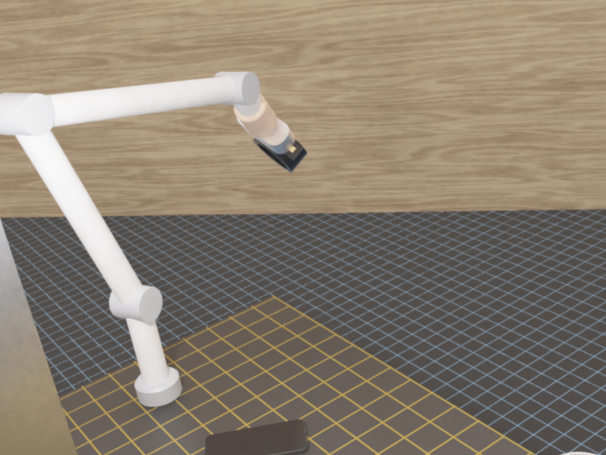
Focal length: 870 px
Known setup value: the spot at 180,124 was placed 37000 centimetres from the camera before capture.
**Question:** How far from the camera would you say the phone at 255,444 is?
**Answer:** Its depth is about 128.7 centimetres.

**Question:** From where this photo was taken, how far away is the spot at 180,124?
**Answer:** I think there's been a mix-up: it looks like 371.4 centimetres, not 37000 centimetres.

